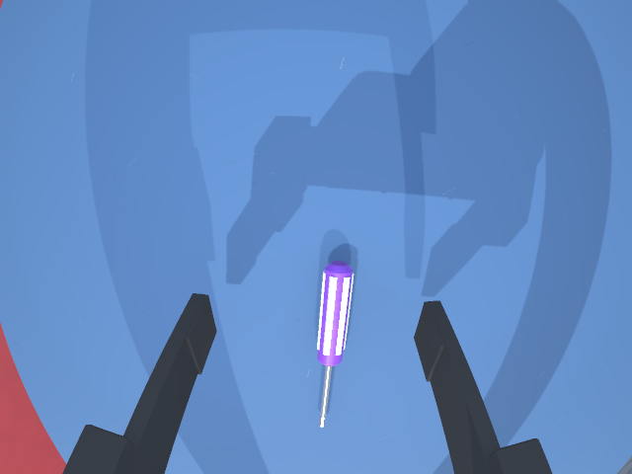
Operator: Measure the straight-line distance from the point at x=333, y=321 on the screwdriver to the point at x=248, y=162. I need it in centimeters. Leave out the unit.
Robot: 9.1
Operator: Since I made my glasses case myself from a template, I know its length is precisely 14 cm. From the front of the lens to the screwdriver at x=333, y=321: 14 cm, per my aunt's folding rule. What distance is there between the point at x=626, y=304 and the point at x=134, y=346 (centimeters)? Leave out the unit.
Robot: 35.1
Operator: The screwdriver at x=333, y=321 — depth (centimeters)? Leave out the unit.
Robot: 14
